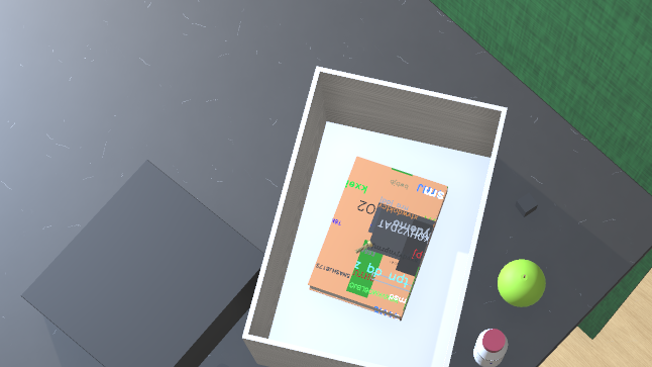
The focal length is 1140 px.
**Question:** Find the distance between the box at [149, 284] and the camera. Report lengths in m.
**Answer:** The box at [149, 284] sits about 1.52 metres away.

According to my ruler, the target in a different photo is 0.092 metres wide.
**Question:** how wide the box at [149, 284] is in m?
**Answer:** 0.24 metres wide.

